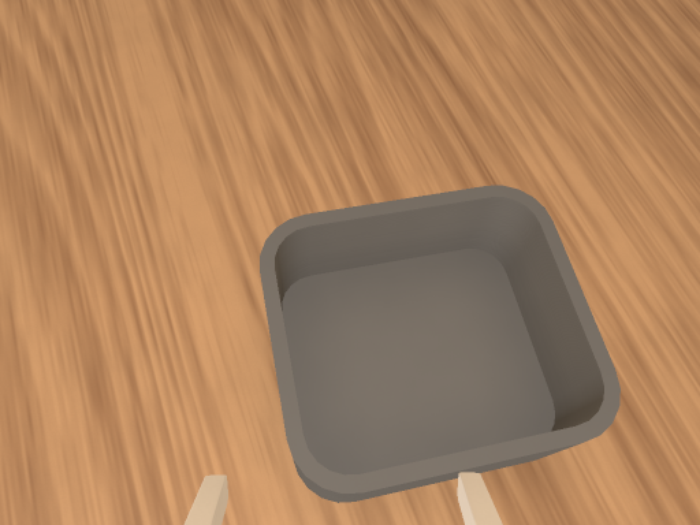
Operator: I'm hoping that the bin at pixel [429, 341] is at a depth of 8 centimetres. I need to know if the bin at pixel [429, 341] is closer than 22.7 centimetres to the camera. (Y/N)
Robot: N
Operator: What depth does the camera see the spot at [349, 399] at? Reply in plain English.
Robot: Its depth is about 30.4 centimetres.
